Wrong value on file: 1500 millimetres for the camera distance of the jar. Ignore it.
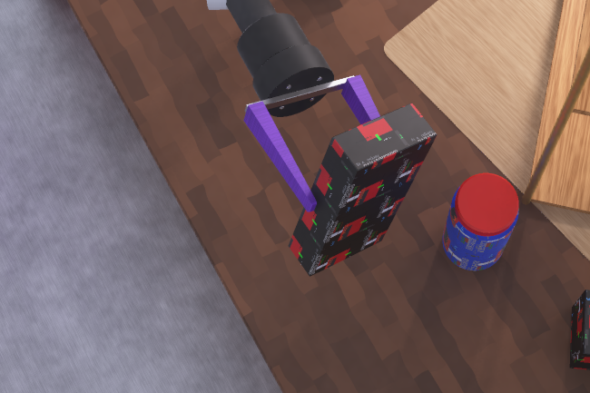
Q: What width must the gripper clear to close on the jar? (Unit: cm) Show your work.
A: Depth: about 113.3 cm
Opposite edges: (449, 211), (511, 232)
Apparent span = sqrt((511 - 449)^2 + (232 - 211)^2) = 65 px
Focal length: about 1200 px
Actual span = depth * apparent span / focal length = 113.3 * 65 / 1200 = 6.1 cm
